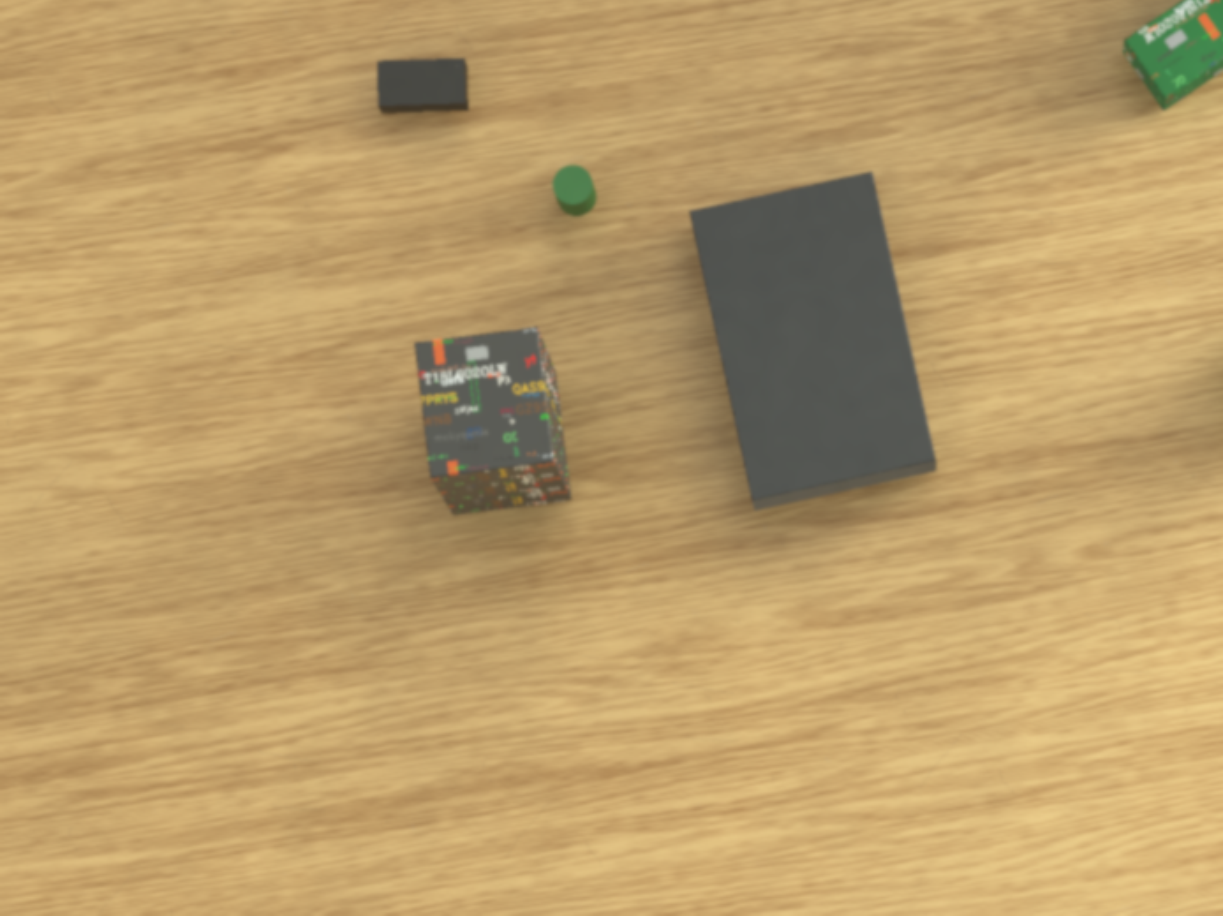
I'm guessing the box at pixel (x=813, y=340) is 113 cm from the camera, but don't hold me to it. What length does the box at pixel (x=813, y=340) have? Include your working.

Distance from the camera ≈ 450.2 cm
Edges: (780, 190), (846, 490)
Size in pixels = √((846 − 780)² + (490 − 190)²) = 307 px
Focal length ≈ 8090 px
Real size = distance from the camera × size in pixels / focal length = 450.2 × 307 / 8090 = 17.1 cm
